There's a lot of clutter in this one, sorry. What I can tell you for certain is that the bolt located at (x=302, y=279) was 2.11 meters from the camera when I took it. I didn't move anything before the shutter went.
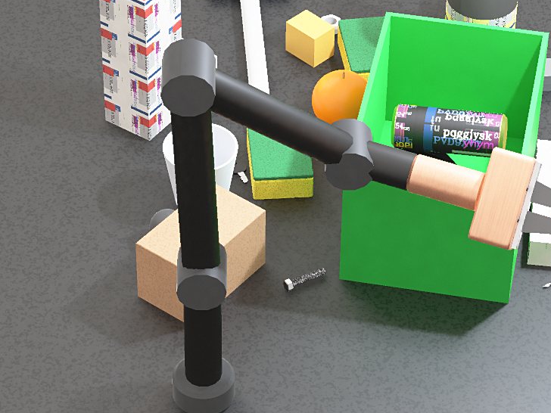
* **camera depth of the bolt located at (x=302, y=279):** 2.11 meters
